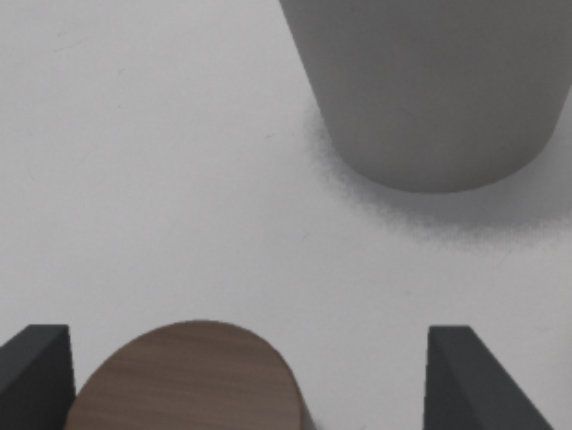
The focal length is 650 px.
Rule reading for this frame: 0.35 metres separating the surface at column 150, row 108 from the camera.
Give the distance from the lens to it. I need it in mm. 350
